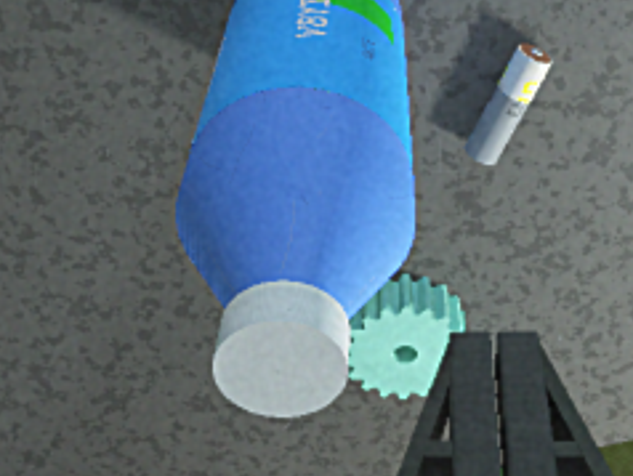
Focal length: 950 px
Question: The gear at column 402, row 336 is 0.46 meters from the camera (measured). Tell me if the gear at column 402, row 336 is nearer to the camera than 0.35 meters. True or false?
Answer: False.

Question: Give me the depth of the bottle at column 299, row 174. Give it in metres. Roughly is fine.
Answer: 0.25

